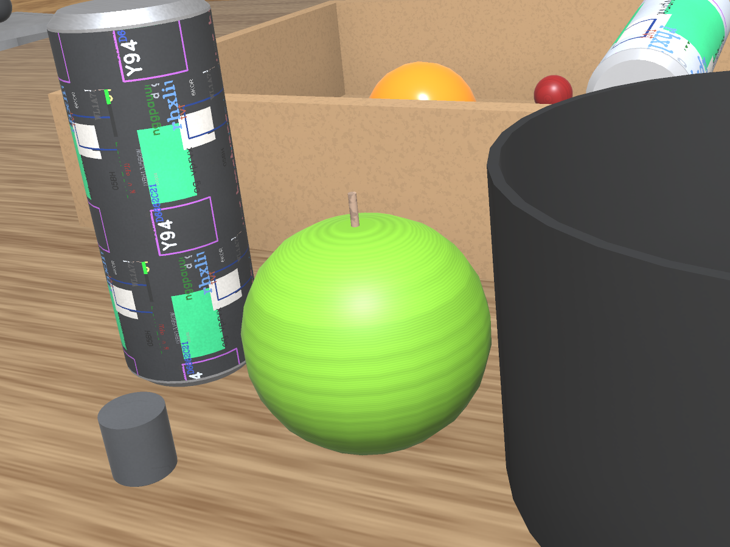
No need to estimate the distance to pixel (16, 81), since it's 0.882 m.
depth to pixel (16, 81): 0.882 m
